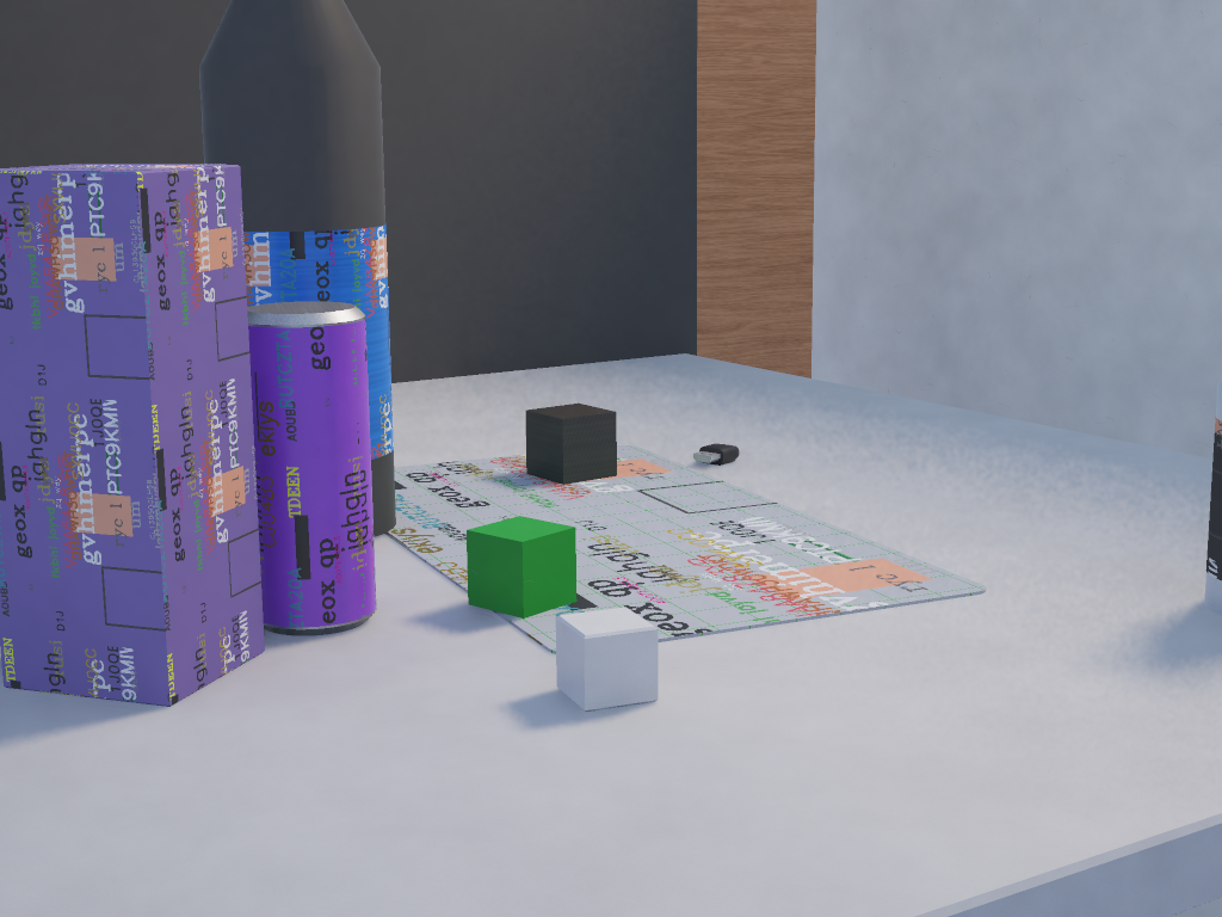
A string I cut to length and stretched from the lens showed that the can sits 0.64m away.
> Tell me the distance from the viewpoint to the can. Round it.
0.64m
